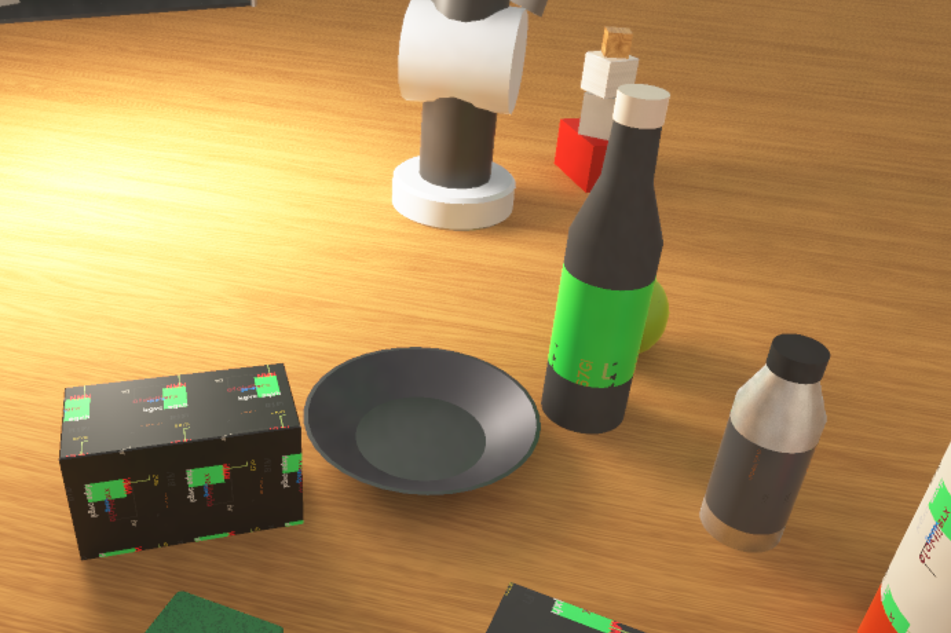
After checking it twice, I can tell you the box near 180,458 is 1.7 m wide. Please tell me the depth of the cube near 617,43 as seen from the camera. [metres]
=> ~0.908 m
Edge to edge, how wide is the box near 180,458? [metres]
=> That 1.7 m doesn't fit this picture. I'd estimate 0.123 m.
